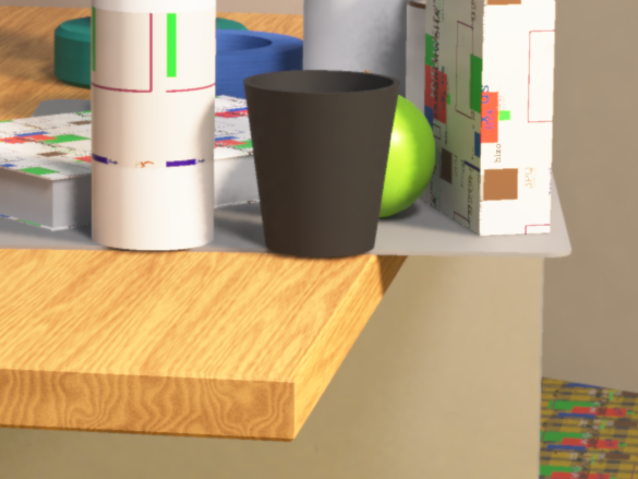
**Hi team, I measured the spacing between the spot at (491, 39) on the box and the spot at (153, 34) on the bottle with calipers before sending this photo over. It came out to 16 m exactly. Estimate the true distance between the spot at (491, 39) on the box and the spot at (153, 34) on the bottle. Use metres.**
16 m can't be right. It looks like about 0.17 m.

